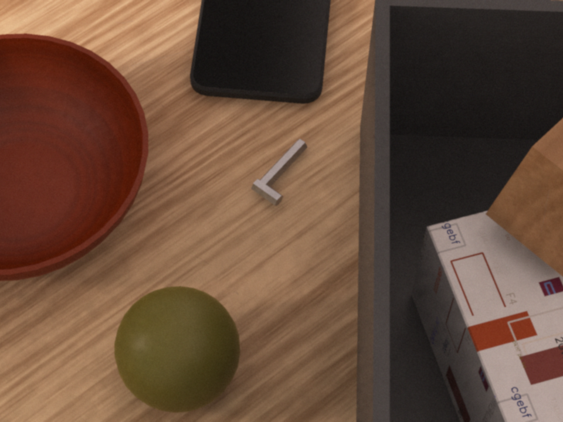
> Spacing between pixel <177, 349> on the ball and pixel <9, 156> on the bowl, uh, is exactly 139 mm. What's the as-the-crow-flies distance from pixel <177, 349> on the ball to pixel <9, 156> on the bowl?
139 mm
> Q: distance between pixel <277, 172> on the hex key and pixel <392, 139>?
53 mm
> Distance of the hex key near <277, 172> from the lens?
543 mm
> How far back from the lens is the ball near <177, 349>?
459 mm
